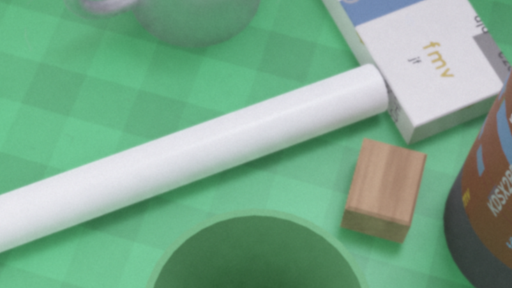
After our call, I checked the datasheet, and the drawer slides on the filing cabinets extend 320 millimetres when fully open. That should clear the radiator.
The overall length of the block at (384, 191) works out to 44 millimetres.
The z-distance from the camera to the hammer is 458 millimetres.
